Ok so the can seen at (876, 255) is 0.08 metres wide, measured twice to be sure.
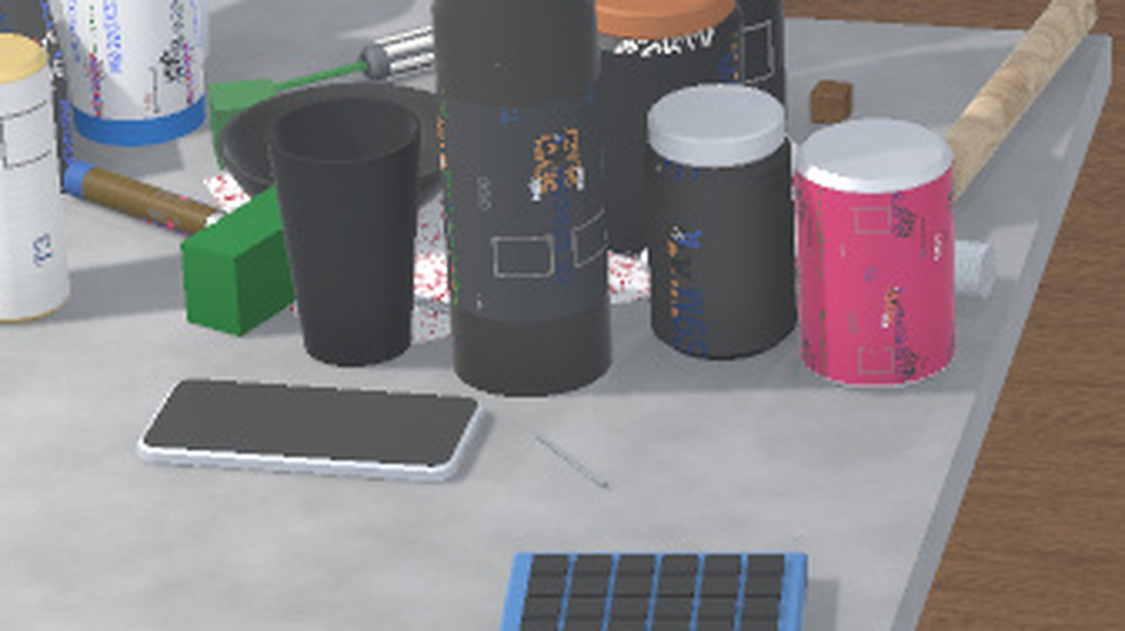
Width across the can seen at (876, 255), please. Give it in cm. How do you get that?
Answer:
Actual size: about 8.0 cm (from the question)
No estimate is needed, so the answer is 8.0 cm.
